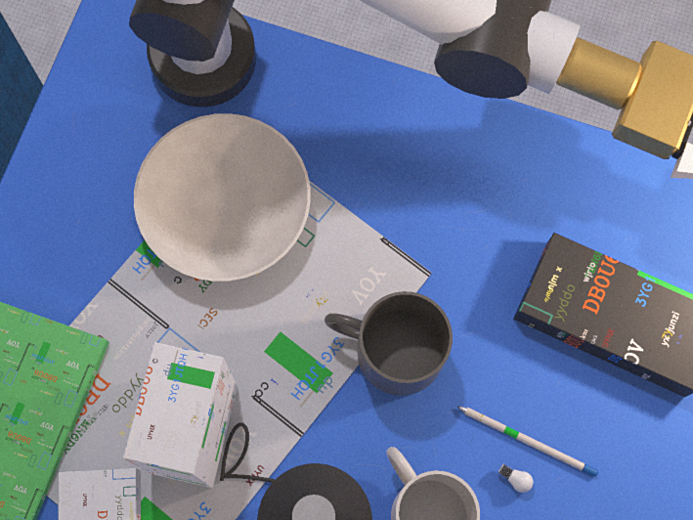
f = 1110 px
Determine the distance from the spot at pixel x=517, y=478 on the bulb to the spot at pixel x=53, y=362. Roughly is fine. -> 47 centimeters
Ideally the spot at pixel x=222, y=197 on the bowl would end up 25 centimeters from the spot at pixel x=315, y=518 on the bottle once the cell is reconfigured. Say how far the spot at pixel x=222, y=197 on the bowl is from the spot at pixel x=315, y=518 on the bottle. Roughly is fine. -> 47 centimeters
